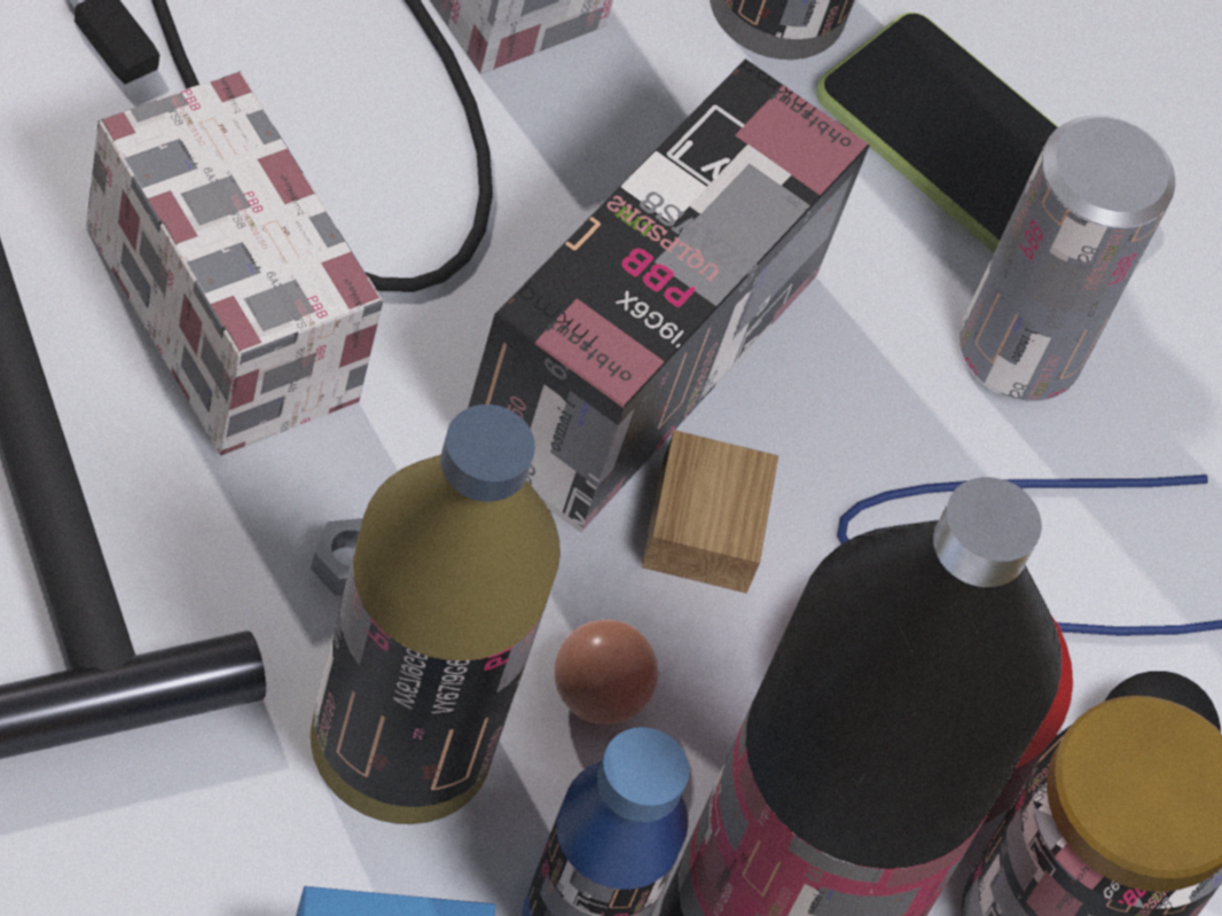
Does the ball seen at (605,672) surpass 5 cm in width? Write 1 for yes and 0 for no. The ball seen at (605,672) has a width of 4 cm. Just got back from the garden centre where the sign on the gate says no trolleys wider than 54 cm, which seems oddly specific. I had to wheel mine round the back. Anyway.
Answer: 0
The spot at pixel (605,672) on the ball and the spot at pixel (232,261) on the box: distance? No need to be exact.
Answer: 22 cm
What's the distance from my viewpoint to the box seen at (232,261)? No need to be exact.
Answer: 151 cm
